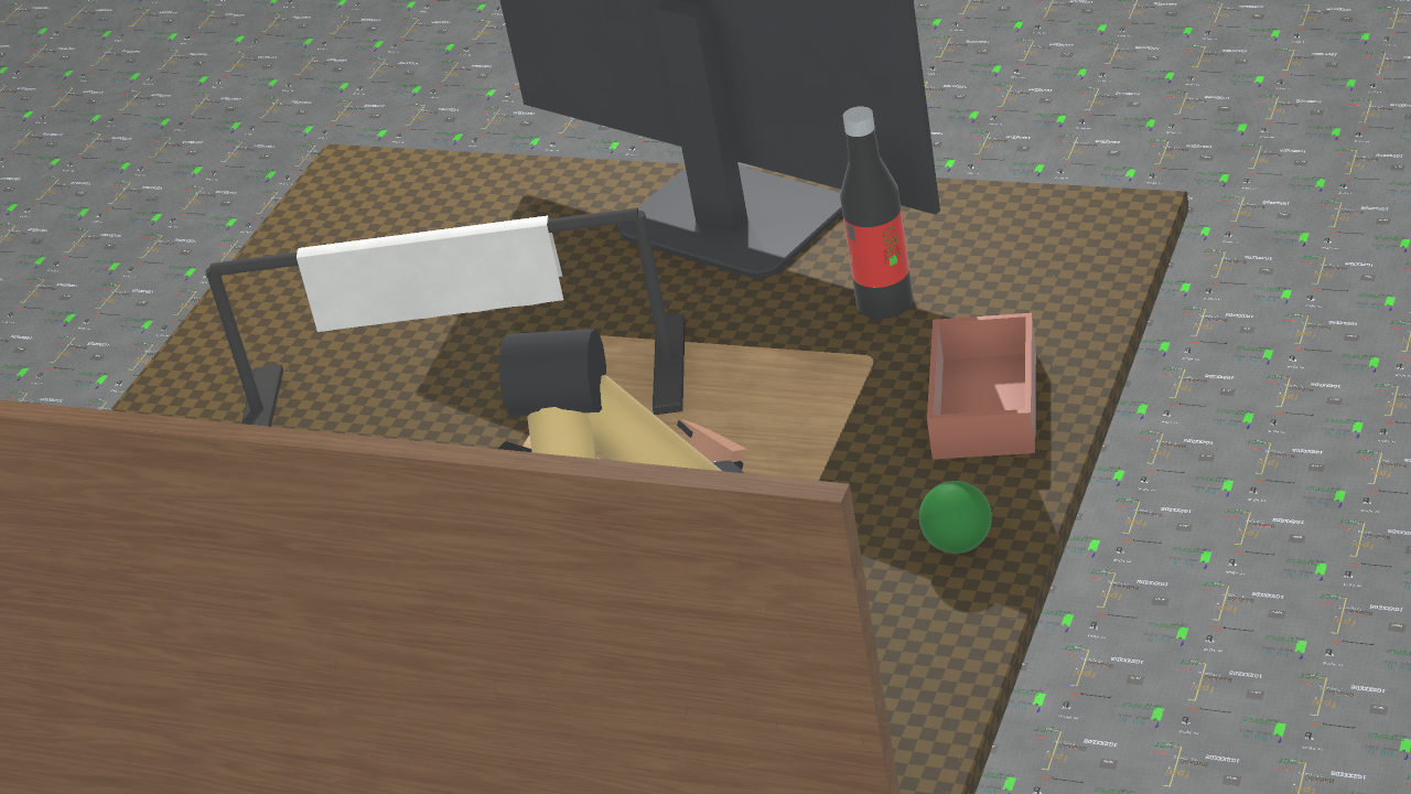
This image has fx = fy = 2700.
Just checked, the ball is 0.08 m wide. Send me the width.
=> 0.08 m.
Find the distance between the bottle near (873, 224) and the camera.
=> About 3.36 m.
